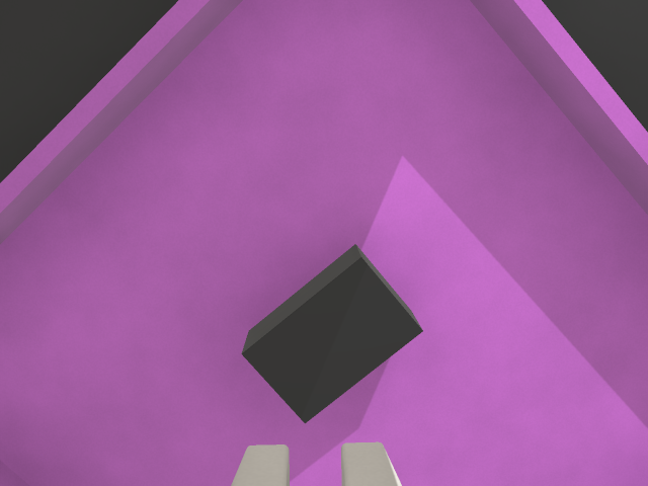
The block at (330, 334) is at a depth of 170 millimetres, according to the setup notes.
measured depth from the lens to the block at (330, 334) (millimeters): 170
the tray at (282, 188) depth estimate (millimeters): 183
